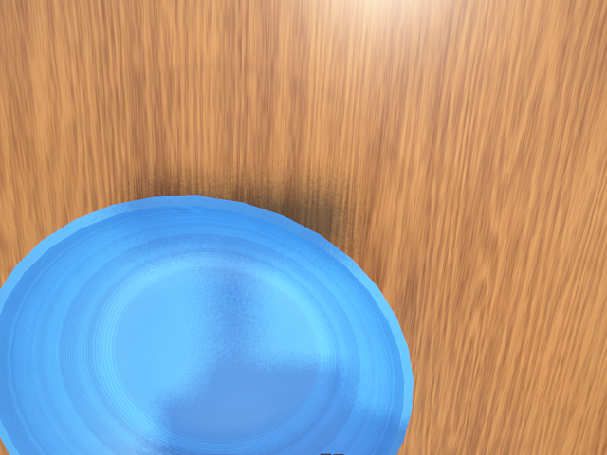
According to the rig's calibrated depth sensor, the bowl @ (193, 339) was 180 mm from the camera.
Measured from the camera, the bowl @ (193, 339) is 180 mm away.
